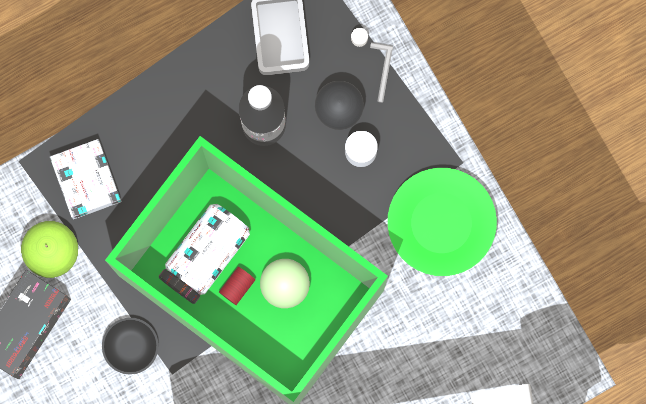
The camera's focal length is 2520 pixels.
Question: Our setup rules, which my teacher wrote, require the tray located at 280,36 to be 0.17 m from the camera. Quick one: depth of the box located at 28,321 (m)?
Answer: Roughly 3.35 m.

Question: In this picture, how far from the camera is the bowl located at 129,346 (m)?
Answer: Roughly 3.41 m.

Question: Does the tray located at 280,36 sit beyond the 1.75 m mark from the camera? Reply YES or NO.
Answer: YES.

